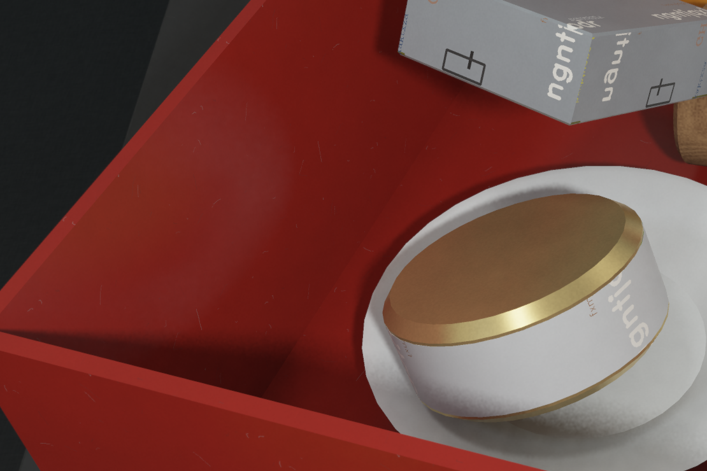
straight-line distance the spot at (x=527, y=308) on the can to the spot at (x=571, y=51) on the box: 7.5 cm
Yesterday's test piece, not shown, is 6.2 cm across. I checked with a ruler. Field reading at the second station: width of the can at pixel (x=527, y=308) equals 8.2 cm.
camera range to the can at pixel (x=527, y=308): 37.7 cm
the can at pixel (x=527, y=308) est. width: 8.2 cm
